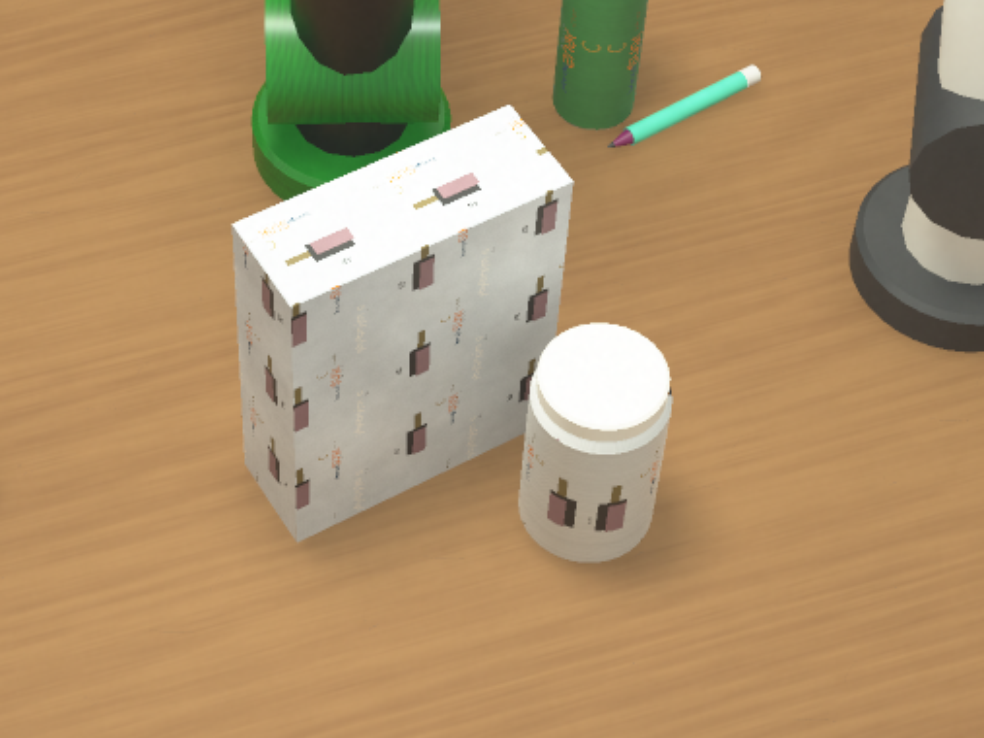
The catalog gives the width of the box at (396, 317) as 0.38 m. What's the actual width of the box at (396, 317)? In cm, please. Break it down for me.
Physical size ≈ 38.0 cm (from the question)
No estimate is needed, so the answer is 38.0 cm.
